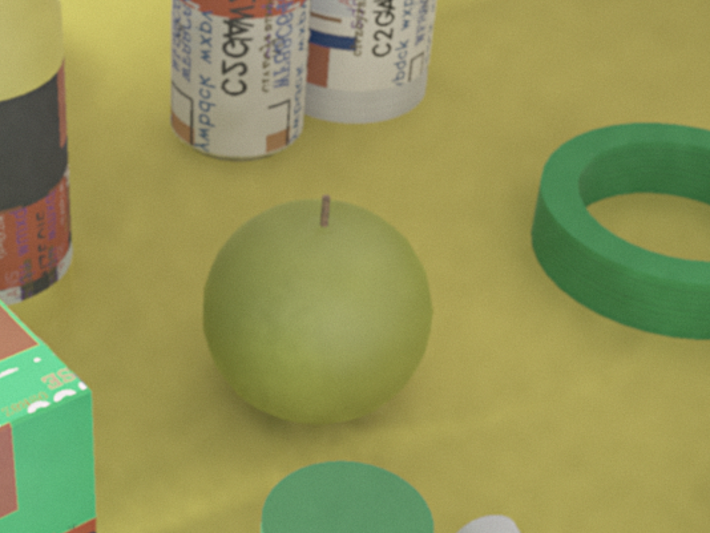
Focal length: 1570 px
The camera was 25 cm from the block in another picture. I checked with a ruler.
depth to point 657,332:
55 cm
